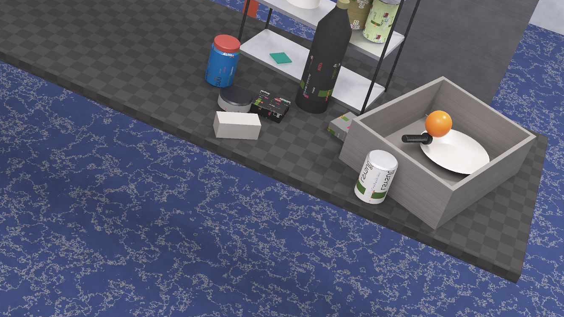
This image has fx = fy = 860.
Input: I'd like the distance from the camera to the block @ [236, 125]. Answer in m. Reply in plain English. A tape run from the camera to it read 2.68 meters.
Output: Depth: 2.68 meters.
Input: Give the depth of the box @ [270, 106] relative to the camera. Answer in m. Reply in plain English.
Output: The camera is 2.83 meters from the box @ [270, 106].
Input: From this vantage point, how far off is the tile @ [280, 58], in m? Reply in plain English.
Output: It's 3.13 meters away.
